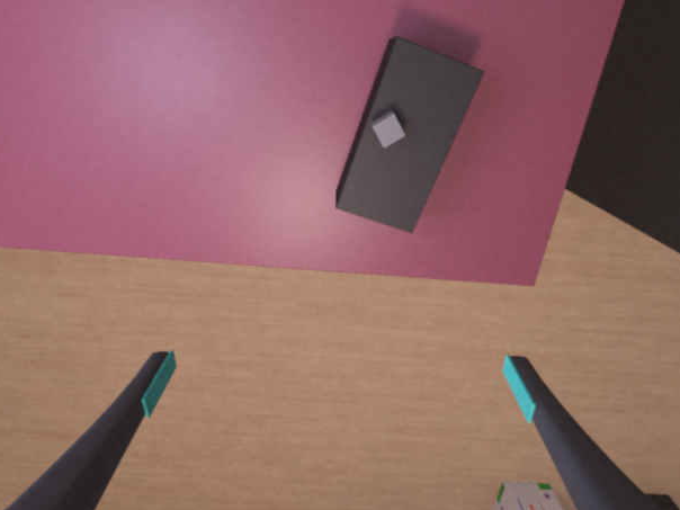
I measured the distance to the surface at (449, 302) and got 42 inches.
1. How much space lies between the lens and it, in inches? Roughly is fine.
42 inches
